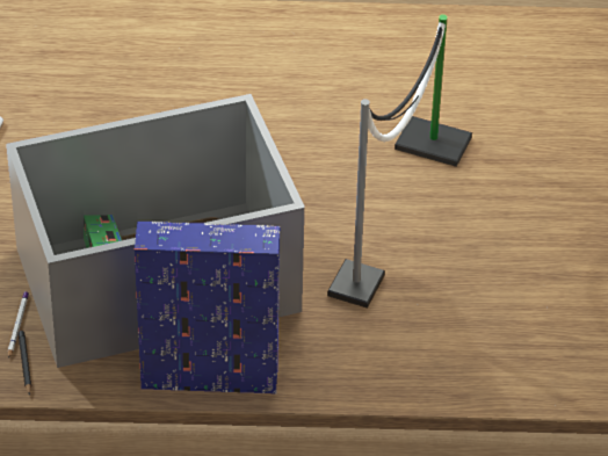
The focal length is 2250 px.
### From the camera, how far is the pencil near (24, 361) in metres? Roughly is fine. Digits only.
3.3

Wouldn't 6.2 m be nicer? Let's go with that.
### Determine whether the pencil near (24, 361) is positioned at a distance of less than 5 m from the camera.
Yes

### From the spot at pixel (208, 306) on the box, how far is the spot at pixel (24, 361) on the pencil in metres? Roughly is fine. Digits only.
0.3

